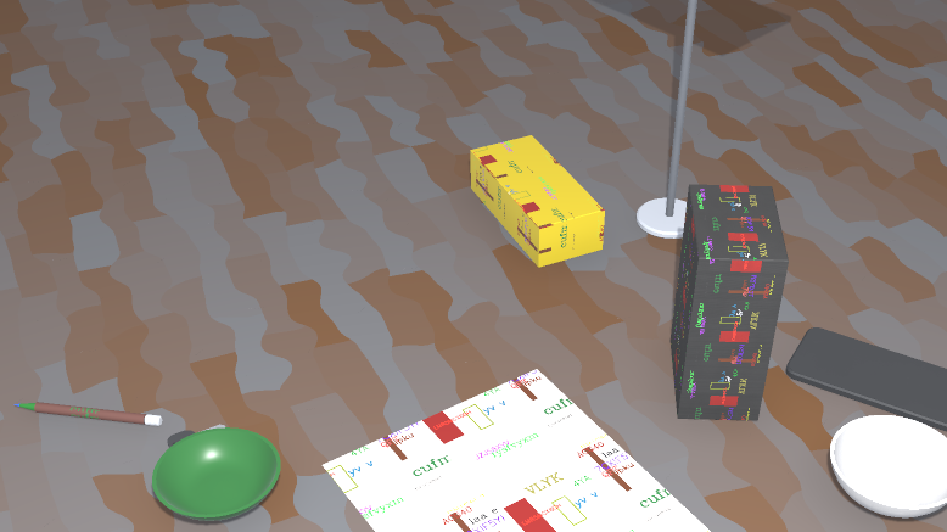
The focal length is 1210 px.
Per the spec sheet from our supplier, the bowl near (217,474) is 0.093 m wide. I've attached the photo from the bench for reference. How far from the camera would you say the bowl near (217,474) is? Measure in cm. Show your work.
True size ≈ 9.3 cm, as given
Endpoints: (152, 474), (278, 474)
Size in the image = 278 - 152 = 126 px
Distance = focal length · true size / size in the image = 1210 · 9.3 / 126 = 89.3 cm
